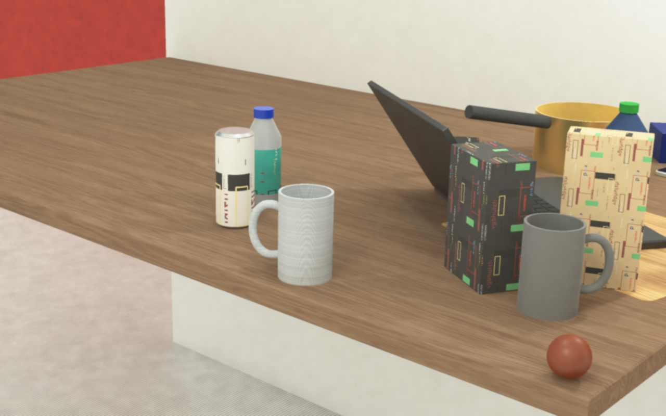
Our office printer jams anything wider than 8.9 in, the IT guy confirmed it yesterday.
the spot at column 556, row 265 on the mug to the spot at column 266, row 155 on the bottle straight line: 21.1 in
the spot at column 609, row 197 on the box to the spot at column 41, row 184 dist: 34.4 in
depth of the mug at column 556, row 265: 44 in
